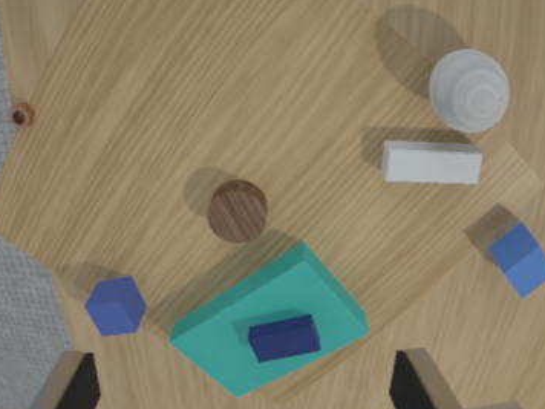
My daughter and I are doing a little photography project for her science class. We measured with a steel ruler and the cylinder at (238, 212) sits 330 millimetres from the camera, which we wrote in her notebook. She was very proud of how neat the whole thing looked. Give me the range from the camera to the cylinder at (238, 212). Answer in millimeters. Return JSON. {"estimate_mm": 330}
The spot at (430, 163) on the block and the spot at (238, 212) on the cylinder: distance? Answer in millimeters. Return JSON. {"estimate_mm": 139}
